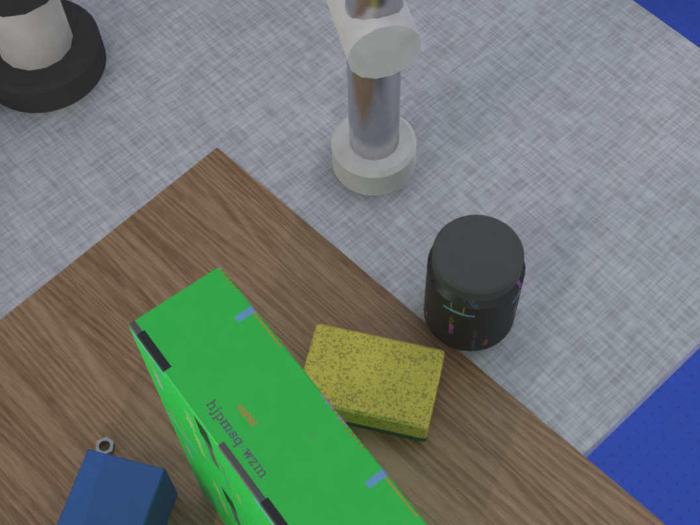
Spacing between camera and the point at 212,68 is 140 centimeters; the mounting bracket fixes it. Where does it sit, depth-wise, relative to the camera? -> 140 centimeters
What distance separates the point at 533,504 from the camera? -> Approximately 110.8 centimeters
